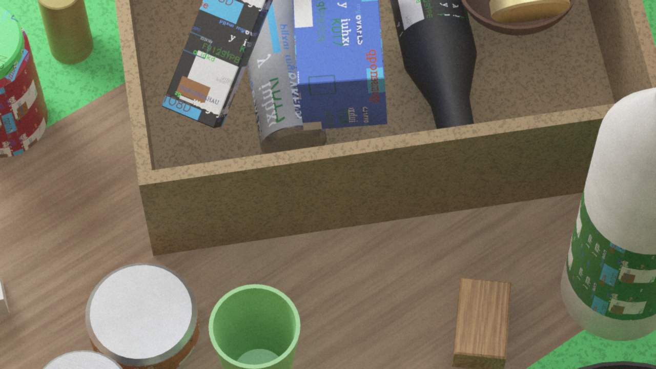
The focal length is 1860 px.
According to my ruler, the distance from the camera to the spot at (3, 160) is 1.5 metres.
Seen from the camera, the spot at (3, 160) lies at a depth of 1.5 metres.
